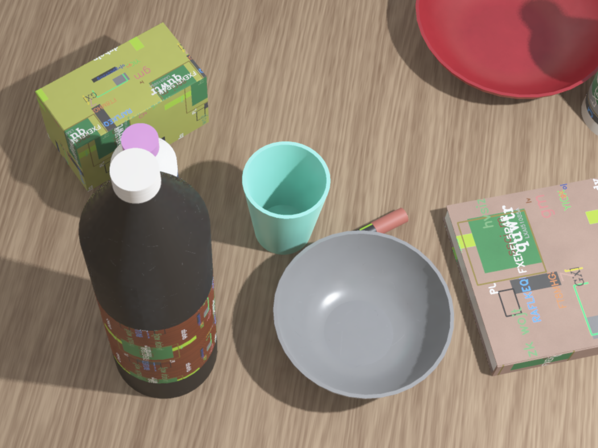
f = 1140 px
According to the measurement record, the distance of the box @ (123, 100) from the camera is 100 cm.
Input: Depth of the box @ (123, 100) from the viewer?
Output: 100 cm
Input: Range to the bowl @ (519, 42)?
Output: 113.8 cm
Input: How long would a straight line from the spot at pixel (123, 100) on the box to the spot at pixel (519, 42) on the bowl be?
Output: 40.5 cm
